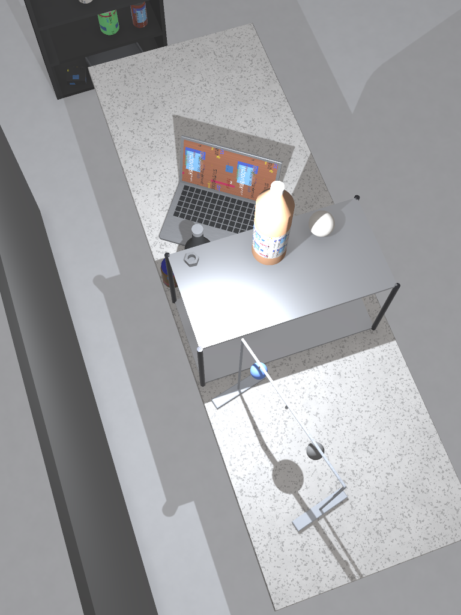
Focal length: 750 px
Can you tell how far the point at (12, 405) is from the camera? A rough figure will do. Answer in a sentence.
In camera coordinates, the point at (12, 405) has a depth of 2.9 m.
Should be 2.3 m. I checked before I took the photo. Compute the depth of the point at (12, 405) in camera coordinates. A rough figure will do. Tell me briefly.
The scene depth at the point at (12, 405) is 2.3 m.
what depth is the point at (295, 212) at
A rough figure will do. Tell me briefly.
The depth of the point at (295, 212) is 1.8 m.
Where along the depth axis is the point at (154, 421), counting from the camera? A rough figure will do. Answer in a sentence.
The distance from the camera to the point at (154, 421) is 2.3 m.
